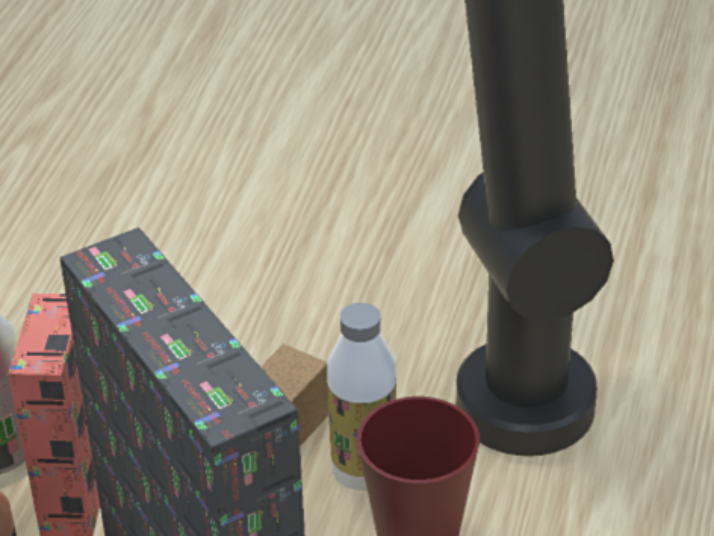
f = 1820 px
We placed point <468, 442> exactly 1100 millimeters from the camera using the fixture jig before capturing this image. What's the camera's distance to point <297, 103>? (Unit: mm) 1507 millimeters.
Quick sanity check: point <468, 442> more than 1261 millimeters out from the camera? Nope.
